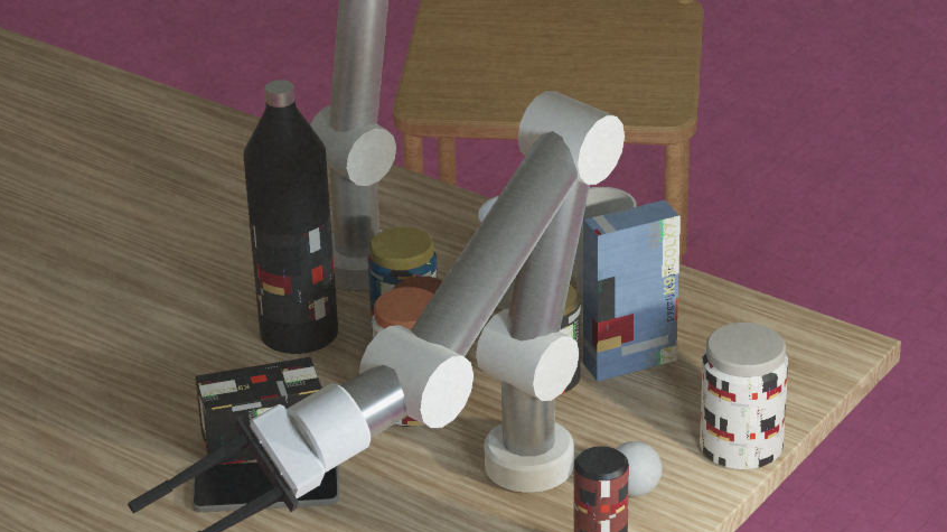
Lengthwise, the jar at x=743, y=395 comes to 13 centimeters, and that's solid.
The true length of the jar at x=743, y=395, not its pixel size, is 13 centimeters.
